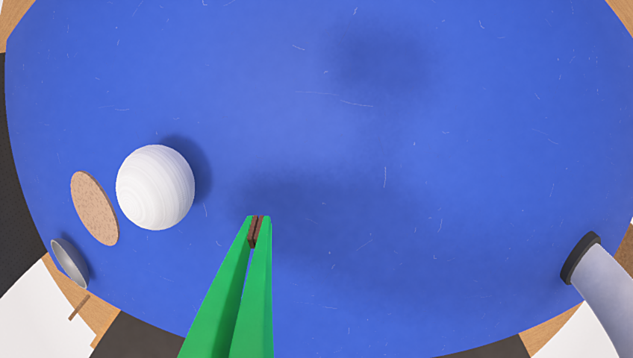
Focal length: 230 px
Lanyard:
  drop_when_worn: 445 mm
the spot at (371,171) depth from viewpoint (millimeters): 148
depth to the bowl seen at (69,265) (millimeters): 224
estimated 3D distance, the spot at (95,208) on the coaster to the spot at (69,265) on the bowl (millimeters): 232
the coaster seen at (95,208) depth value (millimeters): 176
